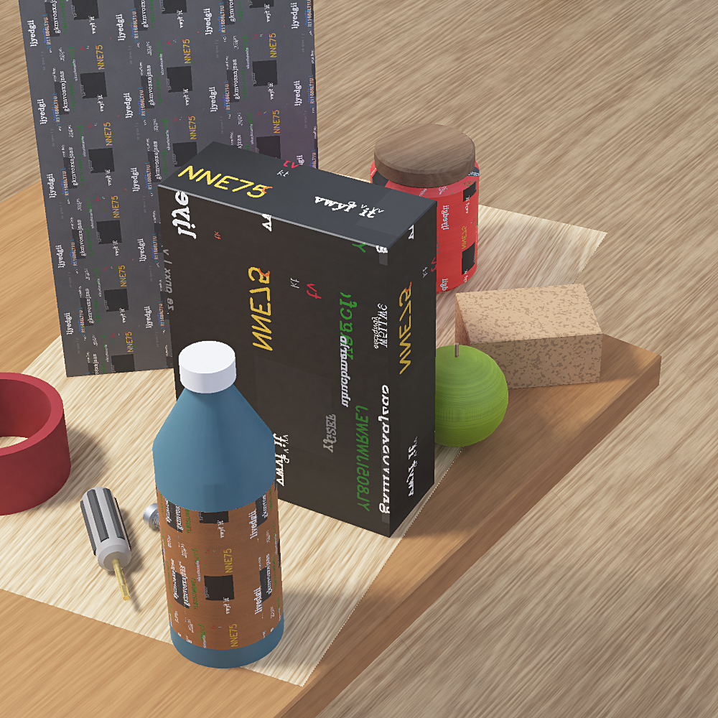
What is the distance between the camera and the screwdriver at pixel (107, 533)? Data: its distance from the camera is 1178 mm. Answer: 1178 mm
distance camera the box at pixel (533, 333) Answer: 1311 mm
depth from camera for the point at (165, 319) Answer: 1331 mm
